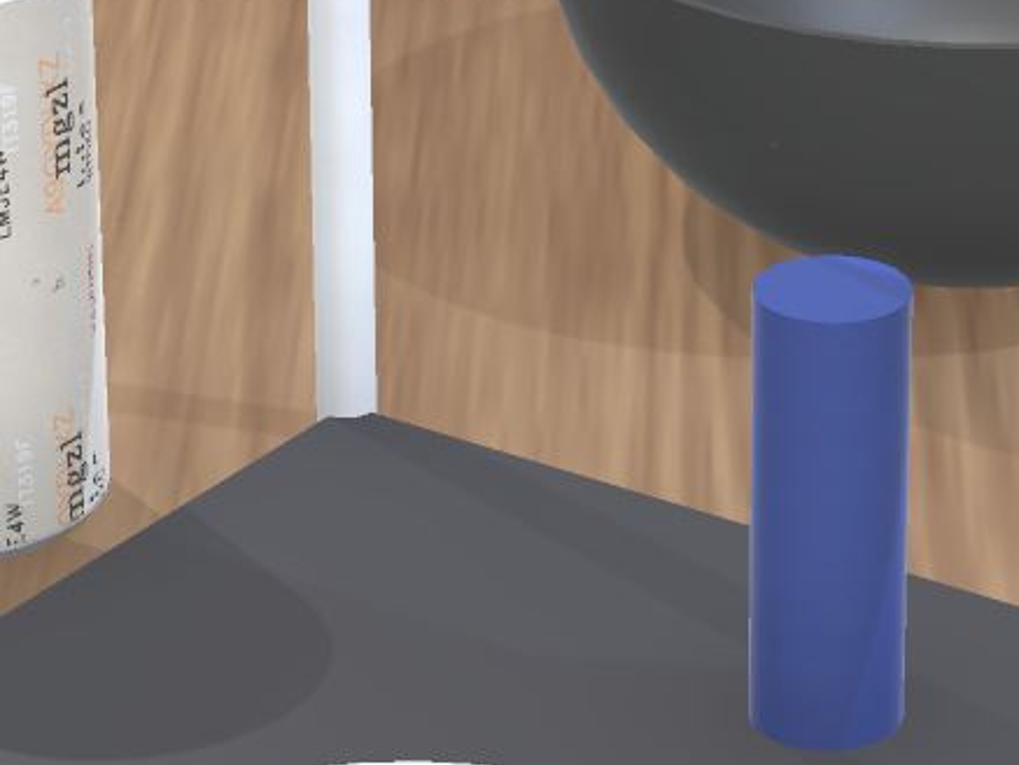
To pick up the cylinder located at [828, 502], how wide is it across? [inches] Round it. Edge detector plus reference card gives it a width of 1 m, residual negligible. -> Roughly 1 inch. The 1 m figure must have the wrong number or unit.
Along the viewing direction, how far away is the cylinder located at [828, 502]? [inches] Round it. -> 44 inches
